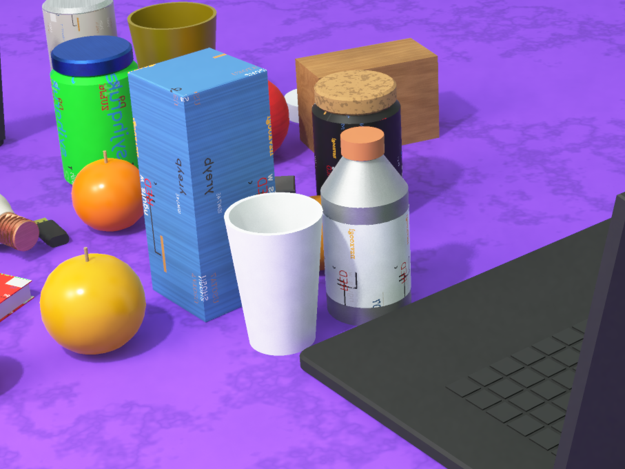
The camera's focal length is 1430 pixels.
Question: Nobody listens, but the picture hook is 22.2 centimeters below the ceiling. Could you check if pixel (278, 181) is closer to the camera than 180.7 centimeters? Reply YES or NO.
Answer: YES.

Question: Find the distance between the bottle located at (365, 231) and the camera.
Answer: 98.2 centimeters.

